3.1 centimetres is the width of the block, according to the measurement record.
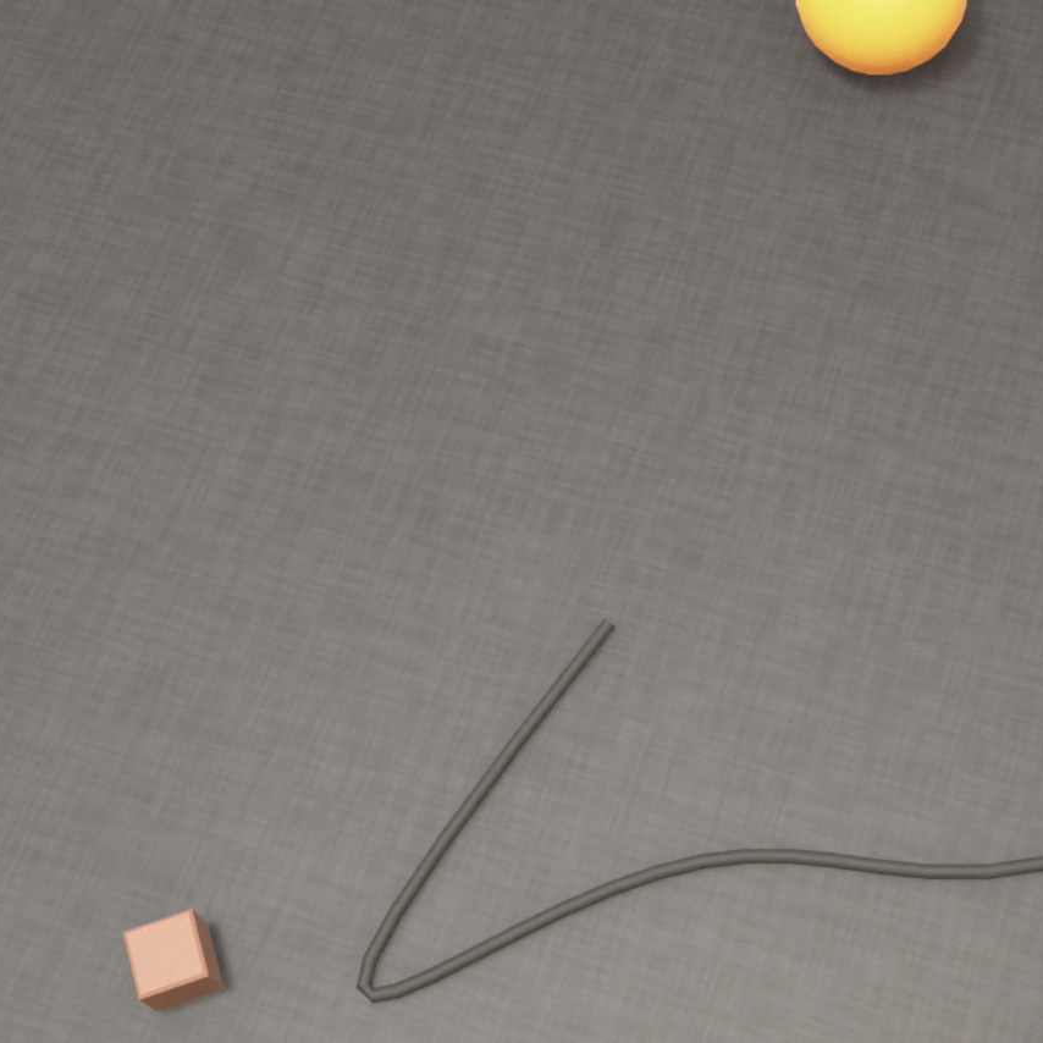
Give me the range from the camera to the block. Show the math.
True span = 3.1 cm, as given
Edges: (133, 973), (213, 947)
Span in pixels = sqrt((213 - 133)**2 + (973 - 947)**2) = 84 px
Focal length ~ 2040 px
Depth = focal length * true span / span in pixels = 2040 * 3.1 / 84 = 75.3 cm
